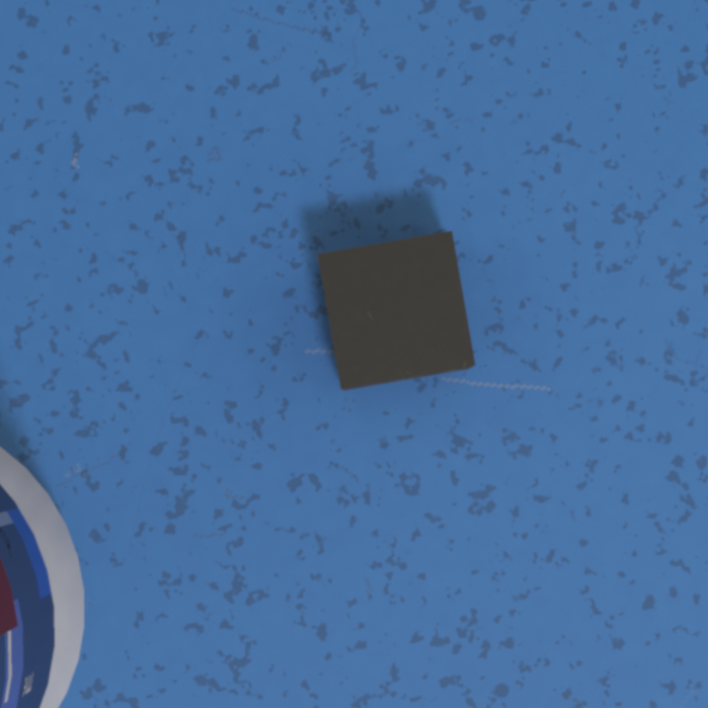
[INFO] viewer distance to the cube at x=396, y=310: 40.3 cm
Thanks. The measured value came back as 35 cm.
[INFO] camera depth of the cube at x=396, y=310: 35 cm
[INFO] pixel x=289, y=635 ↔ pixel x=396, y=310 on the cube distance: 6.9 cm
